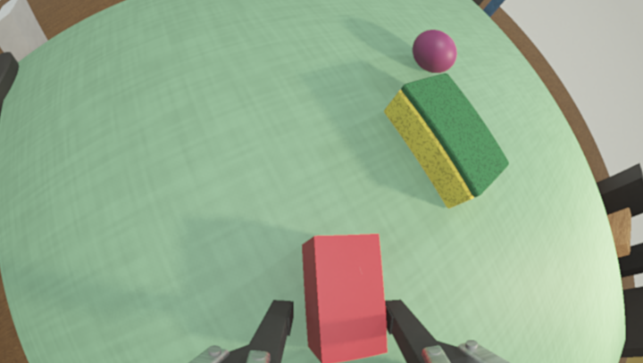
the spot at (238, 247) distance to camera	129 millimeters
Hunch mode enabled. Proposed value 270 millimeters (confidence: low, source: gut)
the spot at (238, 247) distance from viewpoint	129 millimeters
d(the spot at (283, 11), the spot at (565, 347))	478 millimeters
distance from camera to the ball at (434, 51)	189 millimeters
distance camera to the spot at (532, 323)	158 millimeters
